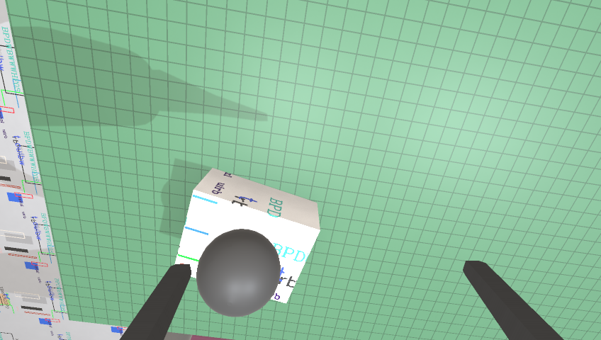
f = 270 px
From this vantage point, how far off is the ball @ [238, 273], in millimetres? 151 millimetres
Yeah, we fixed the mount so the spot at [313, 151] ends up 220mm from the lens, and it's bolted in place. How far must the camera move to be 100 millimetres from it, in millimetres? 120 millimetres
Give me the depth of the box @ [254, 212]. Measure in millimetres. 190 millimetres
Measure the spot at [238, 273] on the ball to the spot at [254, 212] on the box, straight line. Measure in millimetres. 48 millimetres
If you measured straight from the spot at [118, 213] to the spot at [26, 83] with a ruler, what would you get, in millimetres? 118 millimetres
